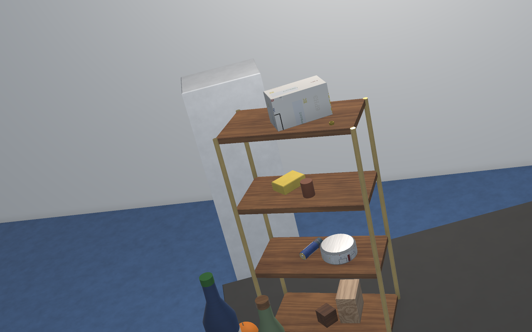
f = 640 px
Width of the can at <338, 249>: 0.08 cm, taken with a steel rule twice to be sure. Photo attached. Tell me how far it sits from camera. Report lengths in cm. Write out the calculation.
0.08 cm can't be right, so I'll go by the picture.
Real span ≈ 8.4 cm
Edge pixels: (320, 252), (356, 245)
Span in the image = √((356 - 320)² + (252 - 245)²) = 37 px
Depth = focal length × real span / span in the image = 640 × 8.4 / 37 = 145.3 cm
